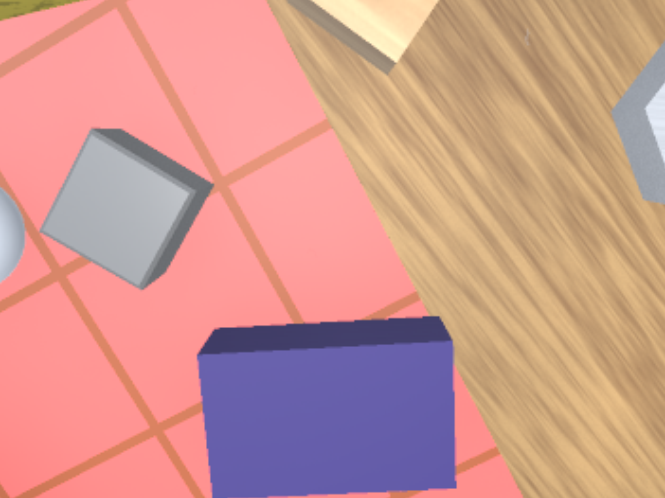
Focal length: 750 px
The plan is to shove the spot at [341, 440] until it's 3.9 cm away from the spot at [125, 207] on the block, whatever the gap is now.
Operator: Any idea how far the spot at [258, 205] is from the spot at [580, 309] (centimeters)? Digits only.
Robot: 8.3
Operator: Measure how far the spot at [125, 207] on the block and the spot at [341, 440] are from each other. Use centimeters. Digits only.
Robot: 6.8
